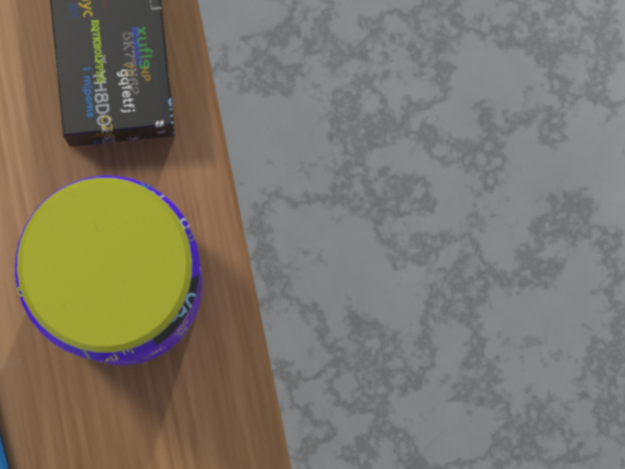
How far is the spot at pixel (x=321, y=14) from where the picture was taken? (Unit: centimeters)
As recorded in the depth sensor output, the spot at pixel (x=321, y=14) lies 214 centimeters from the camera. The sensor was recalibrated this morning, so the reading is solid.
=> 214 centimeters
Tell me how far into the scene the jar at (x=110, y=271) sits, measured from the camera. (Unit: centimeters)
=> About 89.3 centimeters
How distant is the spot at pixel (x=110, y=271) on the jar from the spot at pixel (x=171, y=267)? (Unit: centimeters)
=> About 2.8 centimeters
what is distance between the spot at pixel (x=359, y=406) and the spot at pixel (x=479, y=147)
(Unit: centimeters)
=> About 30.8 centimeters
